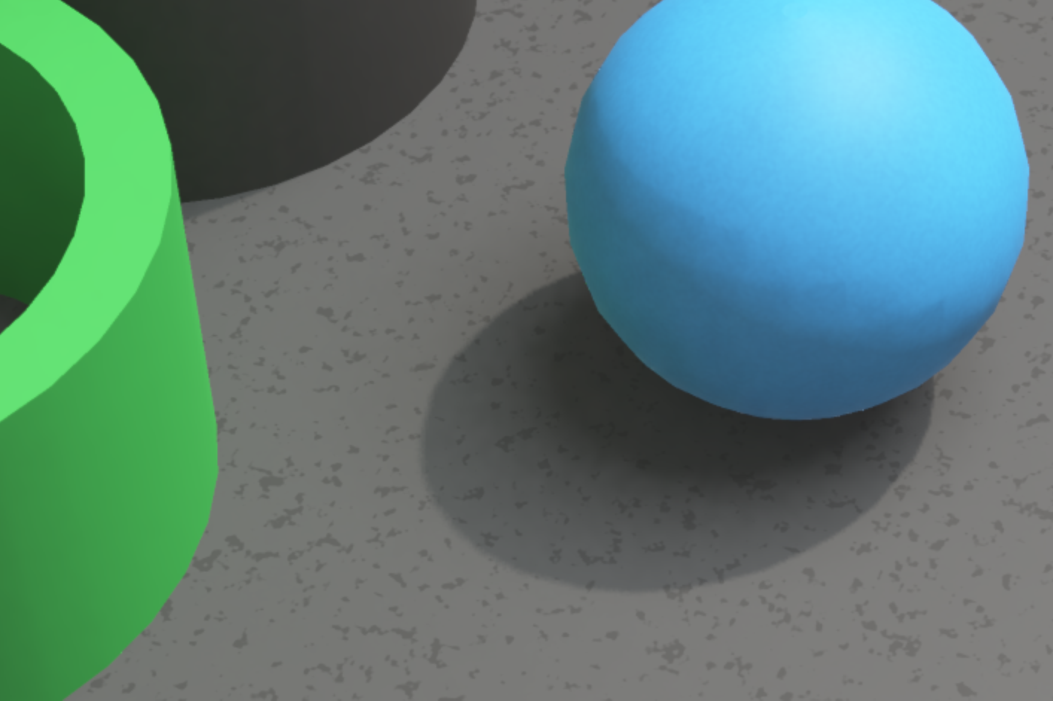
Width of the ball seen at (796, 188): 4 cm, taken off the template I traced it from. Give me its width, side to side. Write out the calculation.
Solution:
True span = 4.0 cm (as stated)
No estimate is needed, so the answer is 4.0 cm.
